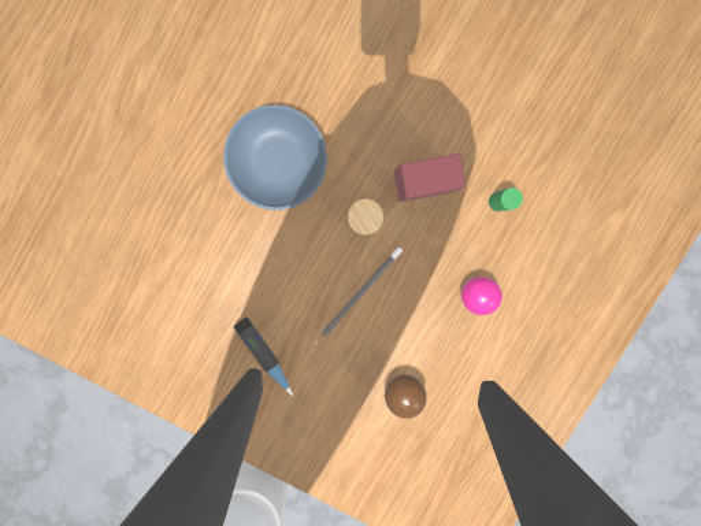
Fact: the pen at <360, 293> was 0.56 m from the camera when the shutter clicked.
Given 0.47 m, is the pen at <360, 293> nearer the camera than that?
No

